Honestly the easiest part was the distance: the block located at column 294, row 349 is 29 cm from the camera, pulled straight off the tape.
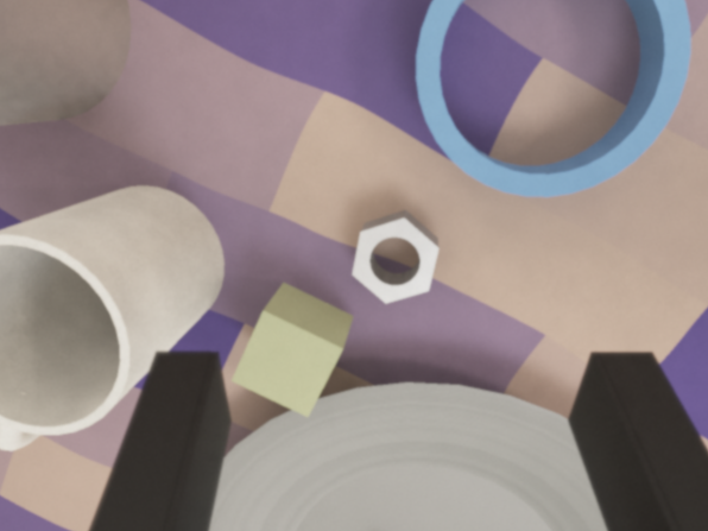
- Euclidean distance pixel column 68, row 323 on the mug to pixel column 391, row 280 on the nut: 17 cm.
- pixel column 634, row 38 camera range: 27 cm.
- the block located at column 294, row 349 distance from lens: 29 cm.
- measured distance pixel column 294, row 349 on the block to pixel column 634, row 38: 22 cm.
